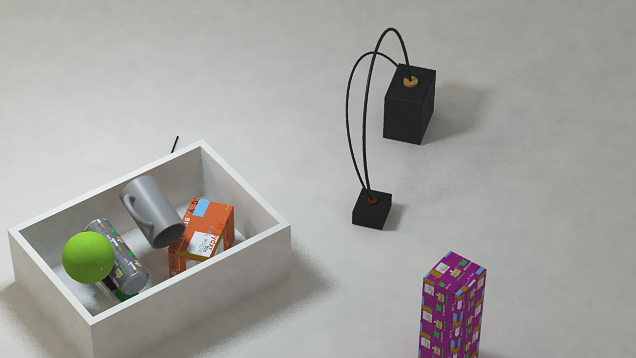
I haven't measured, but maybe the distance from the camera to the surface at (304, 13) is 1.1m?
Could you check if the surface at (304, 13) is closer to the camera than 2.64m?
no

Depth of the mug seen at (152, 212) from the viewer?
2.93m

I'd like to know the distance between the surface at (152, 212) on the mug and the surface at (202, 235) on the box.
0.11m

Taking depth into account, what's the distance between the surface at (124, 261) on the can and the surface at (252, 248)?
0.21m

